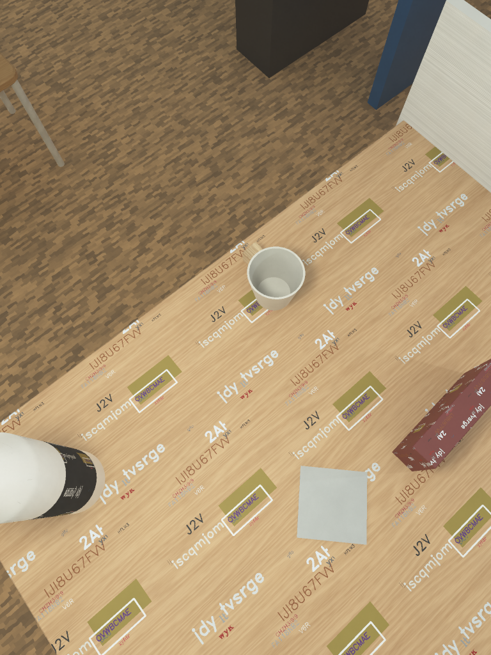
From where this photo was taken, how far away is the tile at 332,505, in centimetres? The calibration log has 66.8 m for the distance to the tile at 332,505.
That 66.8 m doesn't fit this picture. I'd estimate 66.8 centimetres.
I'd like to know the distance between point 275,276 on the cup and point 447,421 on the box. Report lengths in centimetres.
34.2 centimetres
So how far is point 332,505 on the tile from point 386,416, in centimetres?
15.5 centimetres
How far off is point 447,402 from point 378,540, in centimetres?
21.5 centimetres
